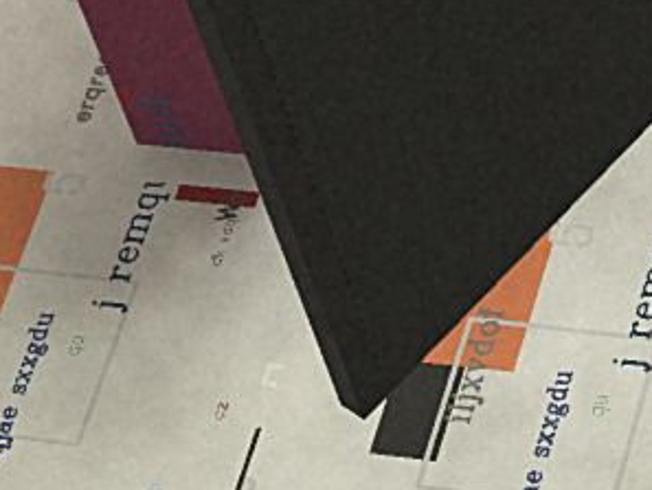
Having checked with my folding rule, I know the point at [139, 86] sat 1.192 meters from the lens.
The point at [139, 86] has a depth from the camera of 1.192 meters.
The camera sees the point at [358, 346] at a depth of 0.985 meters.
